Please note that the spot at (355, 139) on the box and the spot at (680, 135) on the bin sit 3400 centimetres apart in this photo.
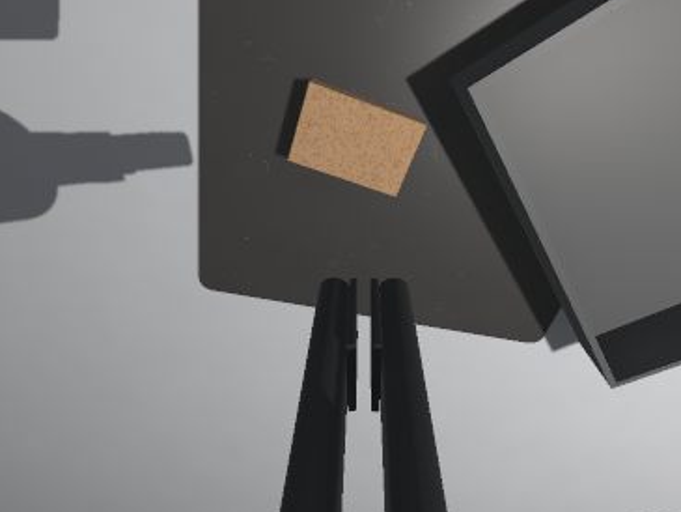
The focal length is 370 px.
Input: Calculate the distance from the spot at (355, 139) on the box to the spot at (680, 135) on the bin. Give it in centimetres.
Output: It looks closer to 25.7 centimetres, so I'd double-check that 3400 centimetres.
